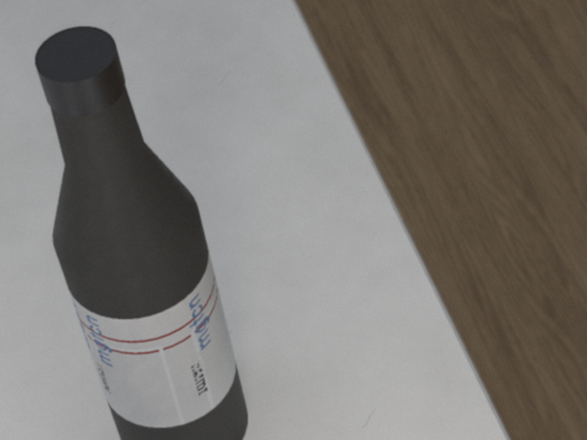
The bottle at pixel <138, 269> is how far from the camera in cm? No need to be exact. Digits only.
66
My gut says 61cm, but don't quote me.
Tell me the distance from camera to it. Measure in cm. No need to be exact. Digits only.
66
